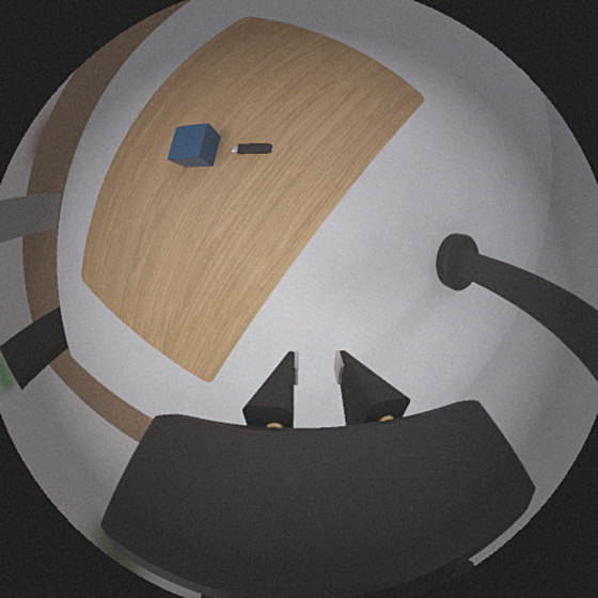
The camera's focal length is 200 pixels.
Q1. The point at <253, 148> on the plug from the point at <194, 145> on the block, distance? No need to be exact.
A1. 3 in.

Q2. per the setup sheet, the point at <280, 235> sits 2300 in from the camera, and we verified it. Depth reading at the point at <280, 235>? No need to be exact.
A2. Roughly 9 in. The 2300 in figure must have the wrong number or unit.

